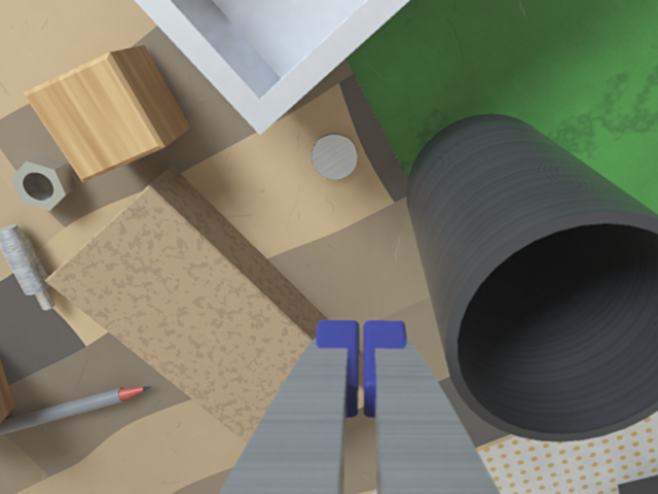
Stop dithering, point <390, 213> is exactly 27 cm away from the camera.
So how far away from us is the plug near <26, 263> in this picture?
~27.8 cm
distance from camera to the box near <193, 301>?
~25.9 cm
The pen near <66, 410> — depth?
~32.4 cm
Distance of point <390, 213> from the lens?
27 cm
